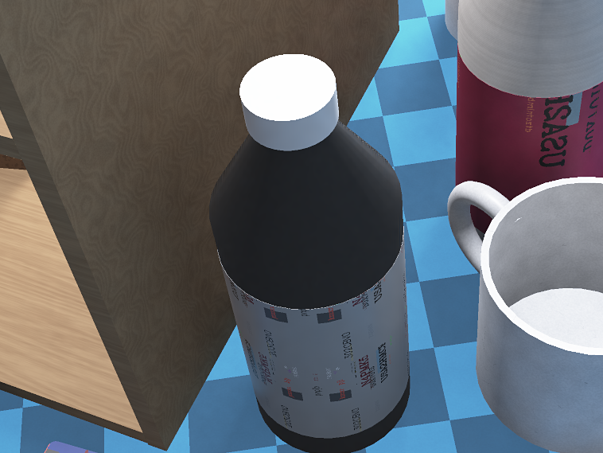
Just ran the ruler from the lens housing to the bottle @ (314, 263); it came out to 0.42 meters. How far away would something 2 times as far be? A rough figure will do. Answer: That would be 0.84 meters.
